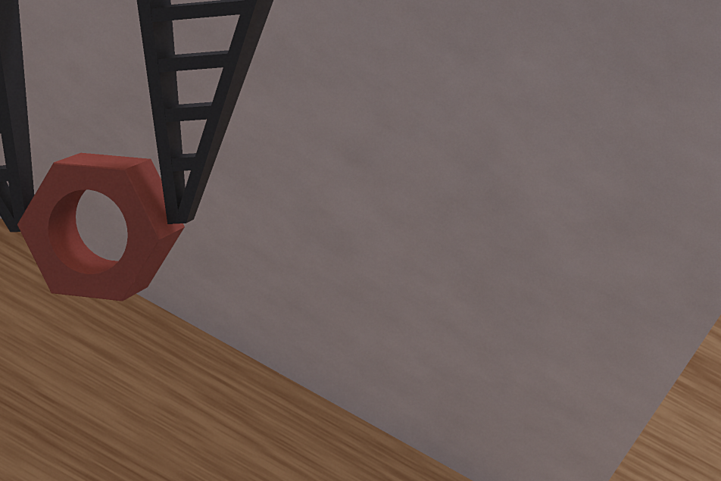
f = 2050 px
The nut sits 499 mm from the camera.
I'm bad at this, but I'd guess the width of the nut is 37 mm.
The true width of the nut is 35 mm.
